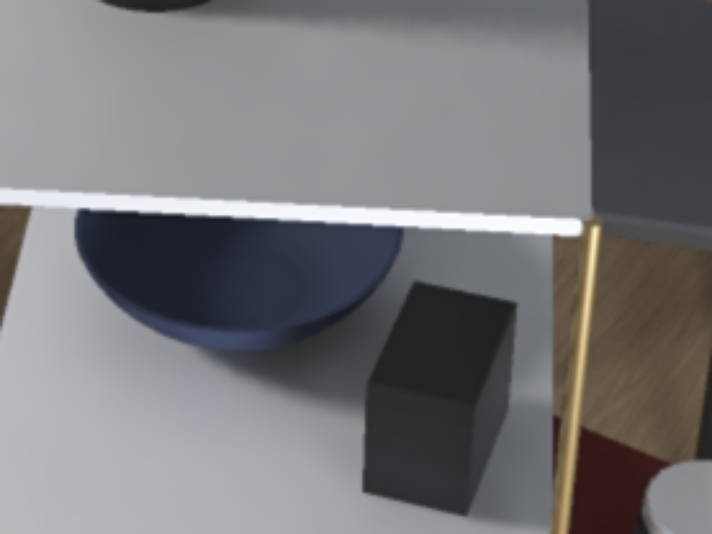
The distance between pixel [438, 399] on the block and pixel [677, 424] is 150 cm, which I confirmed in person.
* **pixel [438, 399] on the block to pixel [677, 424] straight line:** 150 cm
